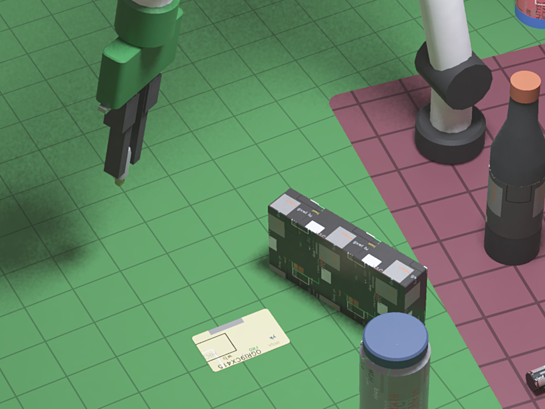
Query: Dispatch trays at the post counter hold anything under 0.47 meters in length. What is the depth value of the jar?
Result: About 1.88 meters
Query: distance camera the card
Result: About 2.08 meters
